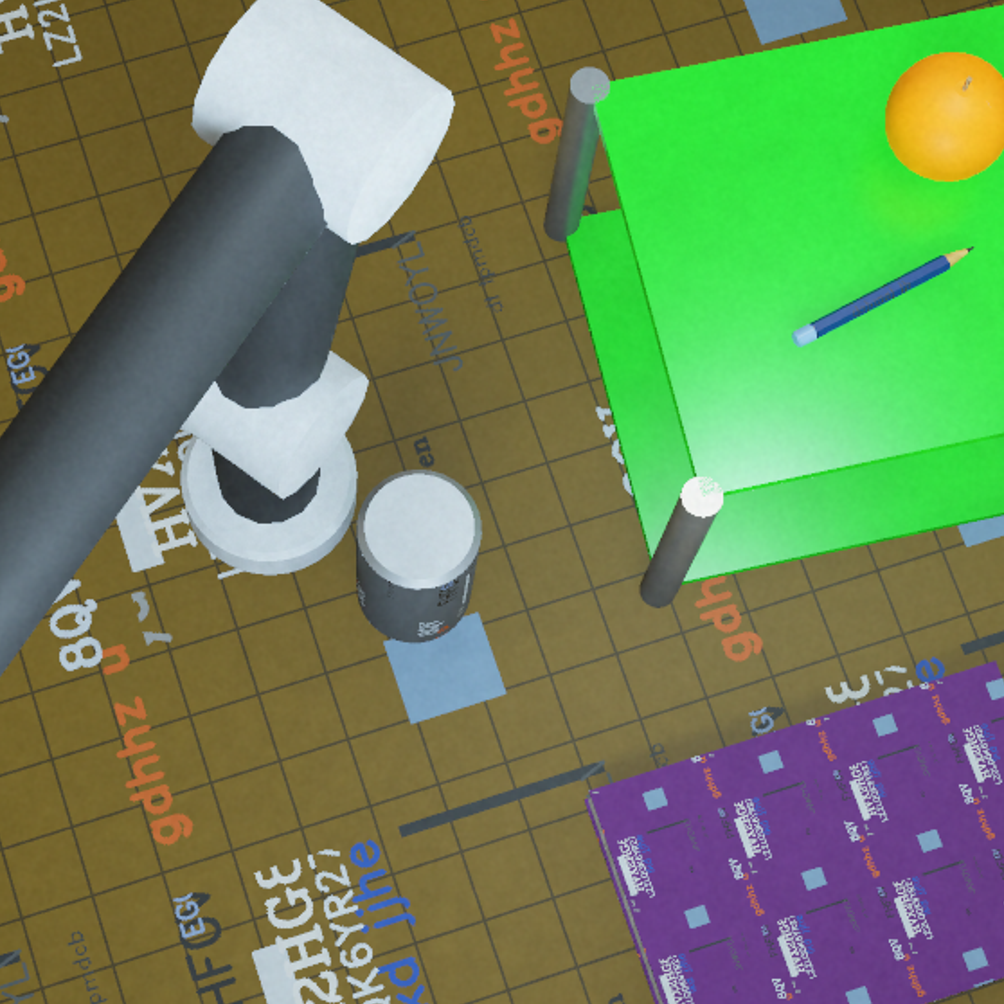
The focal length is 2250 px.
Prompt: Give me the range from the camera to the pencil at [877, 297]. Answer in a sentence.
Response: Relative to the camera, the pencil at [877, 297] sits at a depth of 1158 millimeters.

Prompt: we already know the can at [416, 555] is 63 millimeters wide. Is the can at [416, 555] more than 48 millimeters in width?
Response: yep

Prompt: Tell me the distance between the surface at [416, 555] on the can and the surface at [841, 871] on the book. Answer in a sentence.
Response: A string stretched from the surface at [416, 555] on the can to the surface at [841, 871] on the book would measure 295 millimeters.

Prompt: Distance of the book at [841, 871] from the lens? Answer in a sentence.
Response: The depth of the book at [841, 871] is 1233 millimeters.

